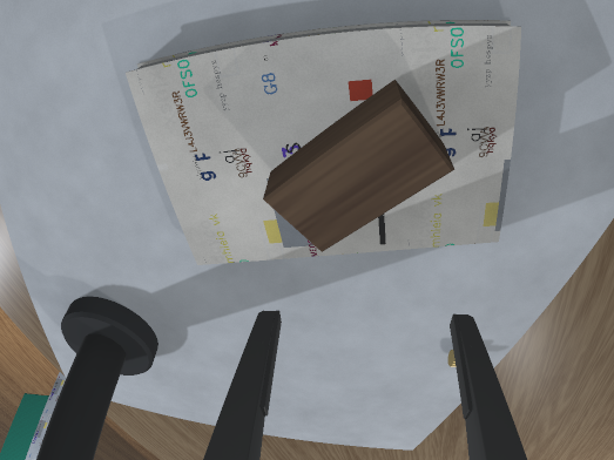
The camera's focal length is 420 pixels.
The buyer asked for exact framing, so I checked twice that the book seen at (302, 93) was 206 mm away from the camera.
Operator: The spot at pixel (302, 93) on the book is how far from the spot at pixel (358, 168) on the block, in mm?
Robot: 49 mm.
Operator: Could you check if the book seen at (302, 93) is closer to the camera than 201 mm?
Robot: No.
